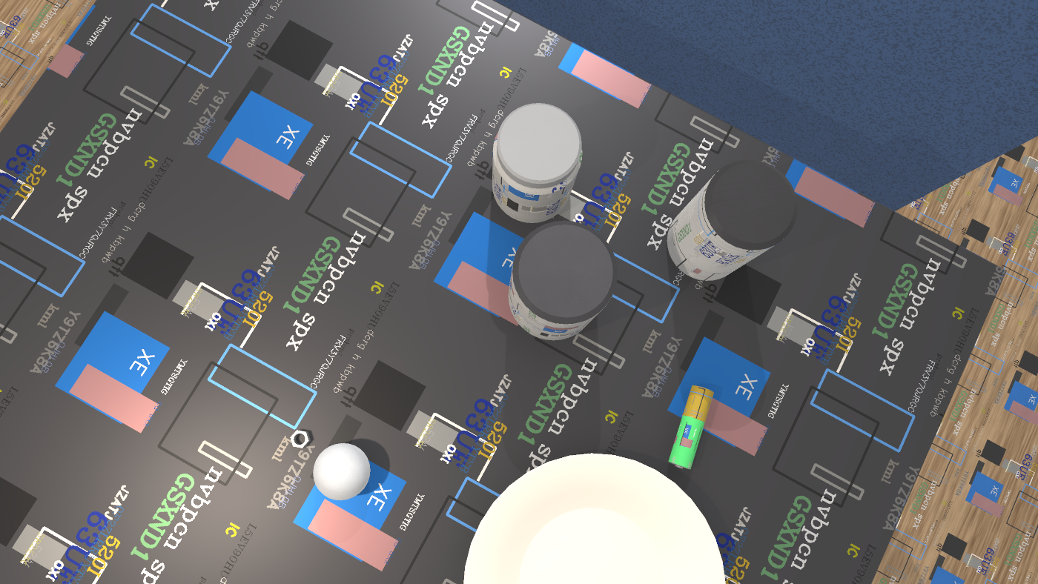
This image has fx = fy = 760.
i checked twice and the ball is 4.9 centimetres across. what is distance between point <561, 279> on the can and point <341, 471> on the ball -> 25.8 centimetres
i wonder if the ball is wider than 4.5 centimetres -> Yes
